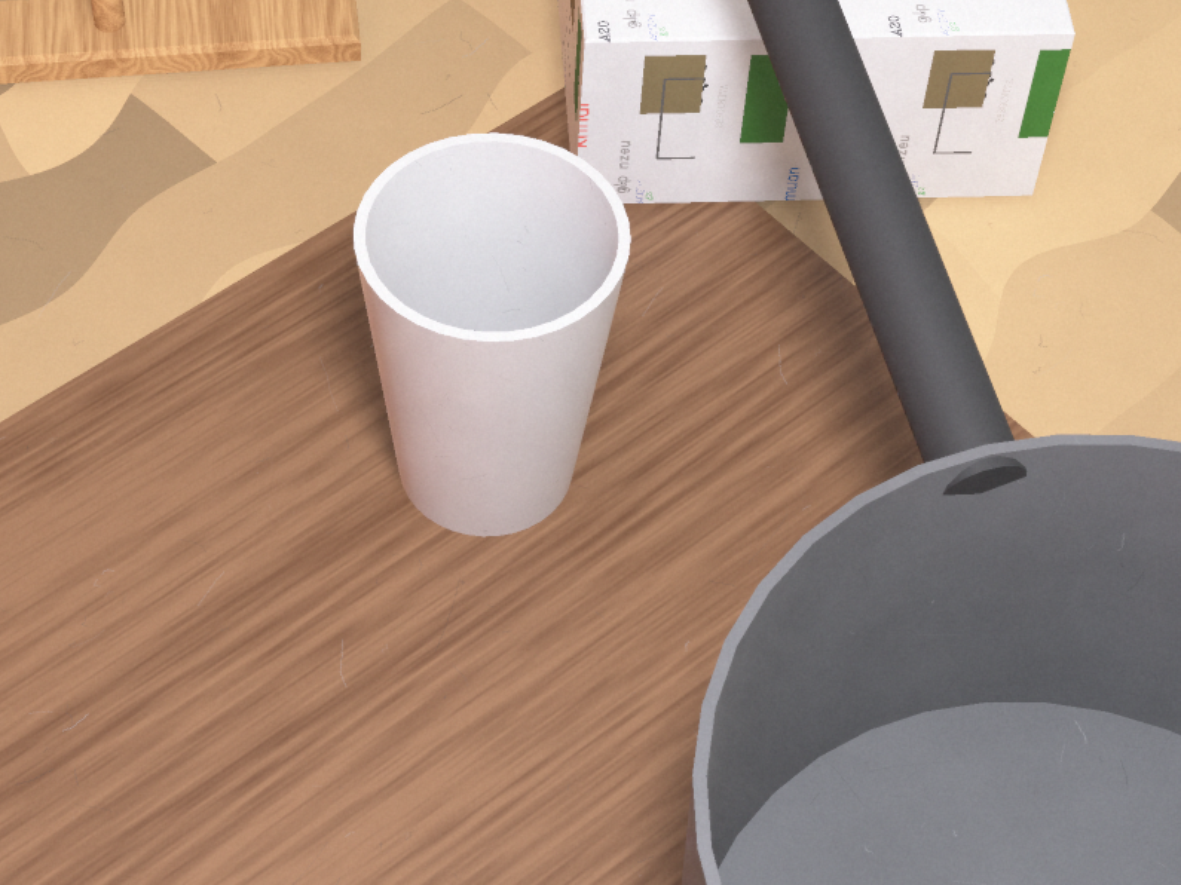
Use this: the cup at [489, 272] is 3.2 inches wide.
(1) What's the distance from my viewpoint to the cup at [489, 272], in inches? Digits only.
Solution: 35.9
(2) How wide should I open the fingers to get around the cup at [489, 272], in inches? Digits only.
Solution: 3.2
